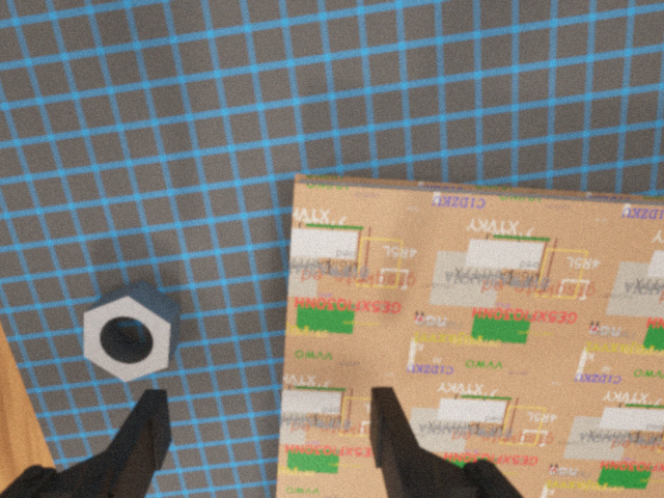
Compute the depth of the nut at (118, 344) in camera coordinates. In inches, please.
about 7 inches

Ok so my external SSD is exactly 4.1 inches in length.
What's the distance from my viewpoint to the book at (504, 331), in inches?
about 6.7 inches

